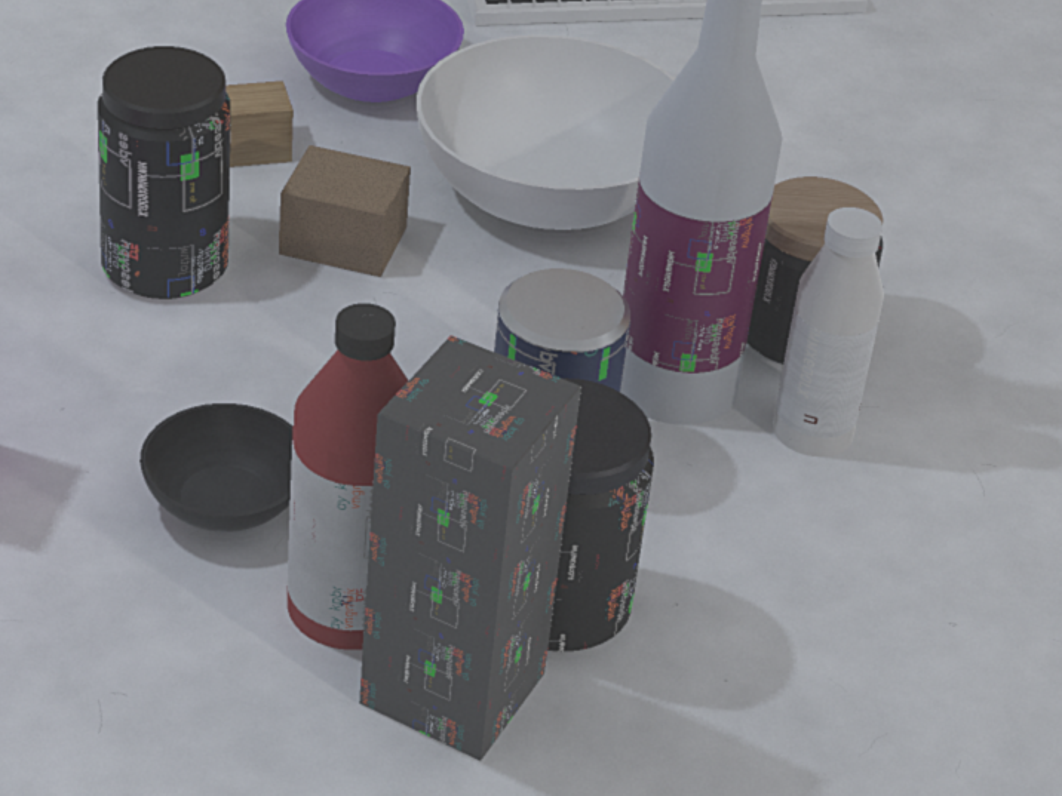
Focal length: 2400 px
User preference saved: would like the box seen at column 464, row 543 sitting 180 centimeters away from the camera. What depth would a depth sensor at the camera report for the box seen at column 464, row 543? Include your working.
Actual span ≈ 9.9 cm
Edges: (370, 535), (558, 559)
Span in pixels = √((558 - 370)² + (559 - 535)²) = 190 px
Depth = focal length · actual span / span in pixels = 2400 · 9.9 / 190 = 125.1 cm
